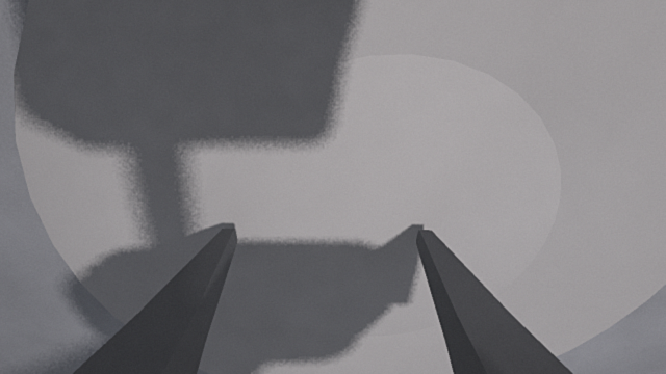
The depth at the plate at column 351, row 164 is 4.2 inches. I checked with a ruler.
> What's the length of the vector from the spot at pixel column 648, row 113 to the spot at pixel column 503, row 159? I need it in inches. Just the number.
1.6
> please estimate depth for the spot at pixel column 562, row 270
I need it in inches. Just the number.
5.2
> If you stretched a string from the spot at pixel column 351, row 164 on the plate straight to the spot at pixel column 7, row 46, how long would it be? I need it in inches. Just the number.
4.4
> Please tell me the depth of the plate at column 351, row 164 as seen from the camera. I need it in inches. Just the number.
4.2
